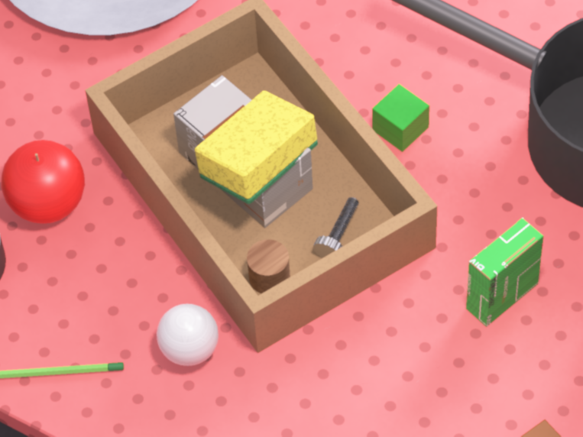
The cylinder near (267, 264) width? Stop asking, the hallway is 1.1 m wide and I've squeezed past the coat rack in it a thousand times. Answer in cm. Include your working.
Distance from the camera: about 200.3 cm
Edge pixels: (247, 268), (288, 264)
Span in the image = sqrt((288 - 247)^2 + (268 - 264)^2) = 41 px
Focal length: about 2160 px
True span = distance from the camera * span in the image / focal length = 200.3 * 41 / 2160 = 3.8 cm
